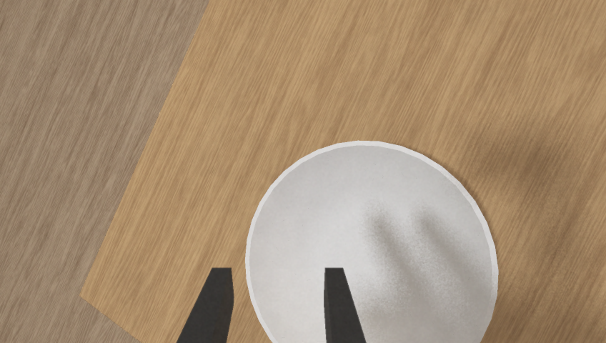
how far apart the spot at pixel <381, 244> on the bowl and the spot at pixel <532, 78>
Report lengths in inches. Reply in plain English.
I'd say 5.9 inches.
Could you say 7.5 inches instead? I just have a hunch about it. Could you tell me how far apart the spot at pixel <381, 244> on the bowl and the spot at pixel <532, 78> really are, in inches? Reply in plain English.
Estimated: 5.9 inches.
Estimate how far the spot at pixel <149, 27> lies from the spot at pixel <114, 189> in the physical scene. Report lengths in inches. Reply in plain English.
About 19.5 inches apart.
